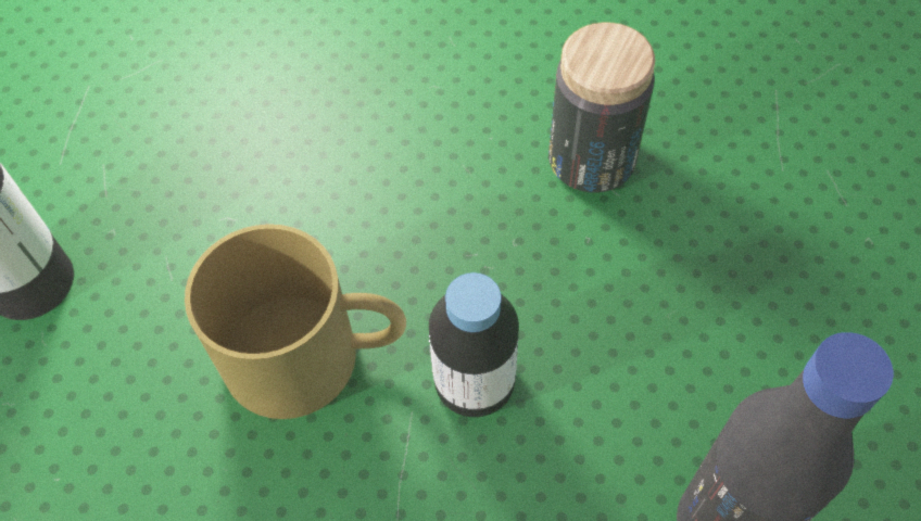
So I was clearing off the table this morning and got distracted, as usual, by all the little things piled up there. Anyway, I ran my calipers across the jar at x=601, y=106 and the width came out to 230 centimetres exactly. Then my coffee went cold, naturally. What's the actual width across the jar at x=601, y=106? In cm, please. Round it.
230 centimetres can't be right. It looks like about 6 centimetres.
